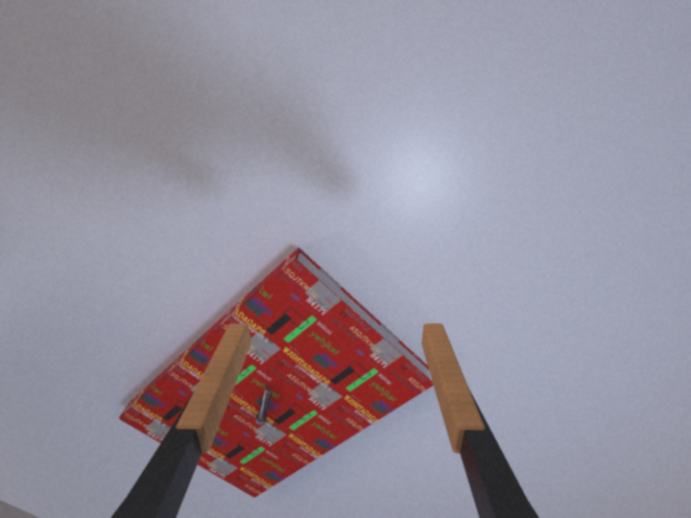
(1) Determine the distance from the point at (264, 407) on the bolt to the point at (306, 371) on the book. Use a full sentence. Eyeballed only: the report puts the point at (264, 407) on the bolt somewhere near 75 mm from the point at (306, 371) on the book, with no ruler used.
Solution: Taking depth into account, the point at (264, 407) on the bolt and the point at (306, 371) on the book are 45 mm apart.
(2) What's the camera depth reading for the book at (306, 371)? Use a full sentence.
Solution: Seen from the camera, the book at (306, 371) lies at a depth of 262 mm.
